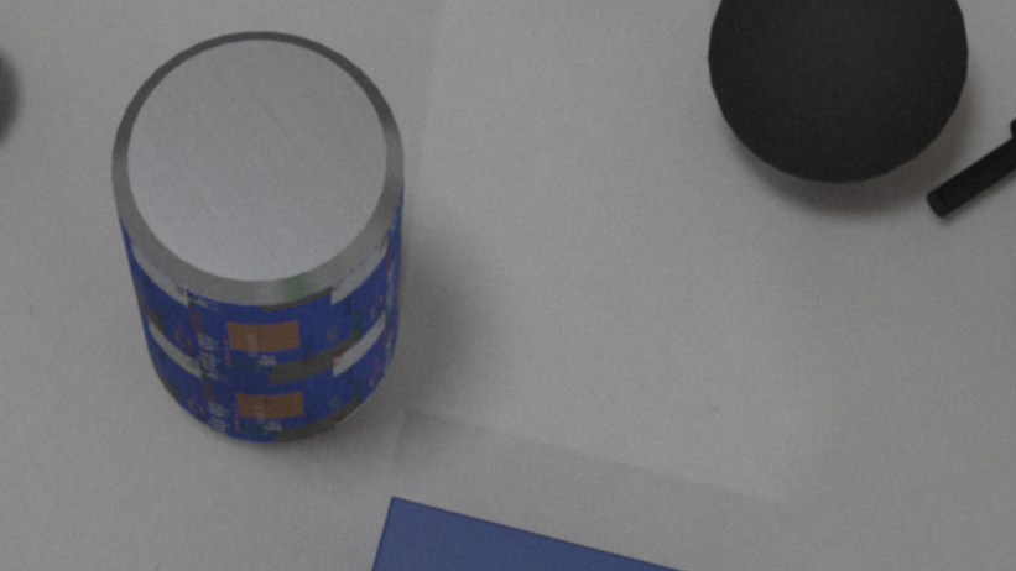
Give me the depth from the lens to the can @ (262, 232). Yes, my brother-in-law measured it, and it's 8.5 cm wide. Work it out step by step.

Real size = 8.5 cm (given)
Edge pixels: (123, 237), (401, 237)
Apparent size = 401 - 123 = 278 px
Focal length ≈ 2940 px
Distance = focal length · real size / apparent size = 2940 · 8.5 / 278 = 89.9 cm
